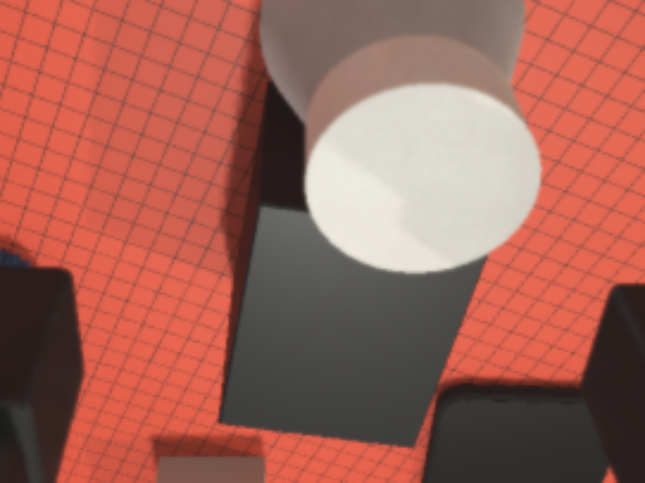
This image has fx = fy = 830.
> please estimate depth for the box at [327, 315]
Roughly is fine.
Approx. 24cm
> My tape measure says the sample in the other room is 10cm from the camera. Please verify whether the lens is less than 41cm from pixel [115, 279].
Yes
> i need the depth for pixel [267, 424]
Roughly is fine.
Approx. 27cm
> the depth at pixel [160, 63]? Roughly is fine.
Approx. 26cm
